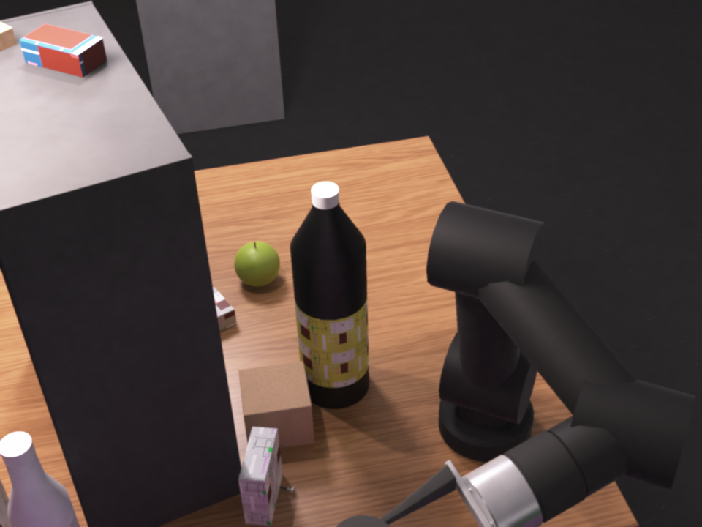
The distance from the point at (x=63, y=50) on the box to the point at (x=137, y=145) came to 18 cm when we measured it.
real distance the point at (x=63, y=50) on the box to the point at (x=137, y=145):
18 cm.
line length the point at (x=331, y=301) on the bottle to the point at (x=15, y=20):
52 cm.
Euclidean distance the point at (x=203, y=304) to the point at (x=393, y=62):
292 cm.
